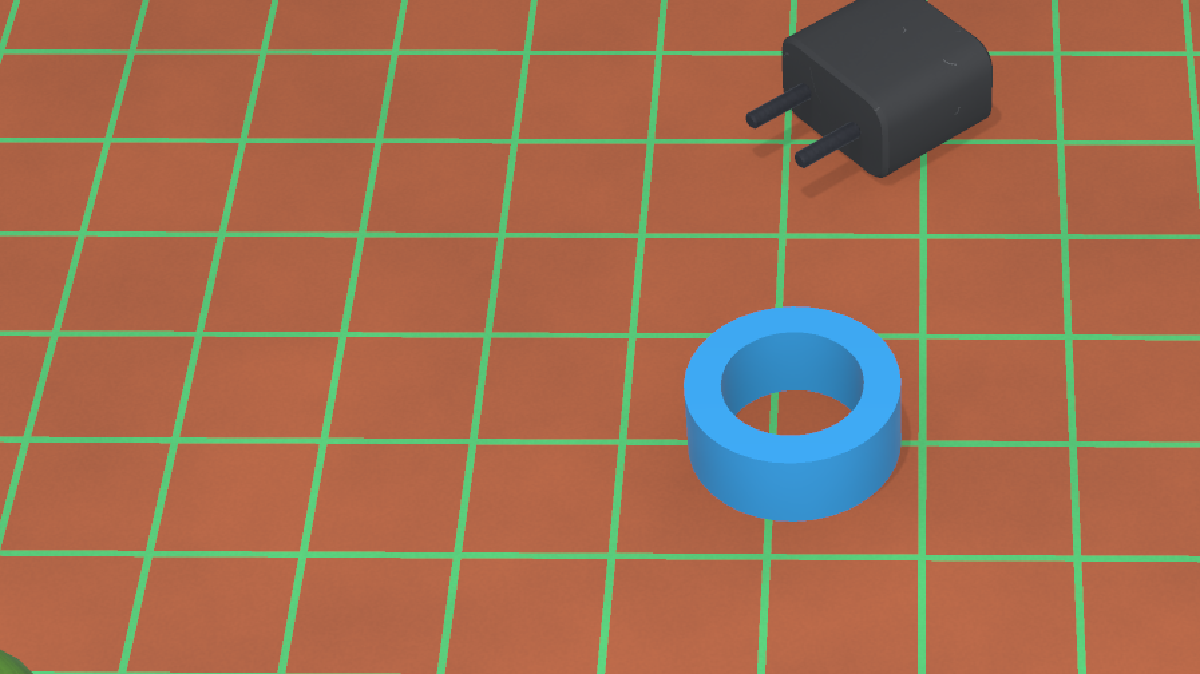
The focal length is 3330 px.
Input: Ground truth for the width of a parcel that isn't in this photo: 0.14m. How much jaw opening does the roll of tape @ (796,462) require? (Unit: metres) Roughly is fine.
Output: ~0.05m.
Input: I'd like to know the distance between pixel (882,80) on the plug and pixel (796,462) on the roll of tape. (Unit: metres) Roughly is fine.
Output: ~0.12m.
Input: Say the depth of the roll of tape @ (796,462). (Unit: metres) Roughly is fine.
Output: ~0.73m.
